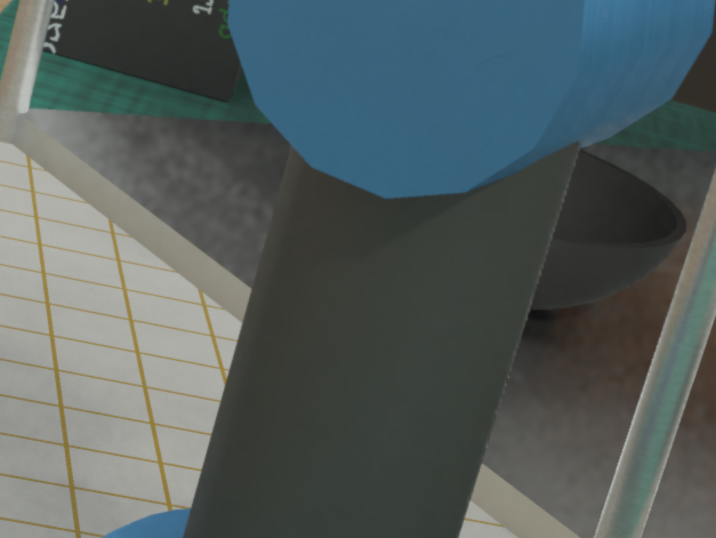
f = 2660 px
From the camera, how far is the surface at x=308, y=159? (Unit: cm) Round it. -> 42 centimetres
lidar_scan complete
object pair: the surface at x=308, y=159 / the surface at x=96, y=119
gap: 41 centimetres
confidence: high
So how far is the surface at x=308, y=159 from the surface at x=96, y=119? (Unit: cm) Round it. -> 41 centimetres
